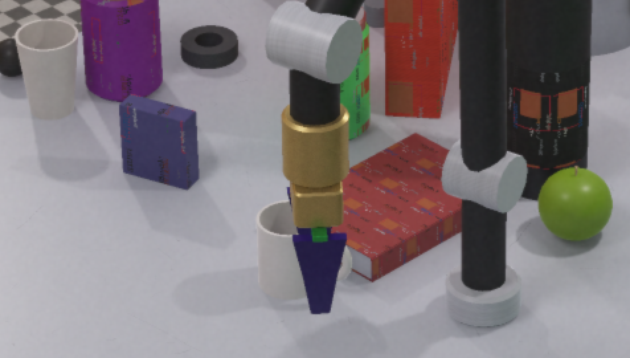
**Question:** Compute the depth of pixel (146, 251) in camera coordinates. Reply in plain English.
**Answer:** Its depth is about 3.26 m.

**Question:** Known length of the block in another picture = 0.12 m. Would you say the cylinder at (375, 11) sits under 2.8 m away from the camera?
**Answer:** no

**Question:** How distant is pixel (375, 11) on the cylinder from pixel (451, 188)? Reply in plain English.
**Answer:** Approximately 0.58 m.

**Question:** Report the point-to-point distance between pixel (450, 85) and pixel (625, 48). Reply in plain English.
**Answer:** Approximately 0.21 m.

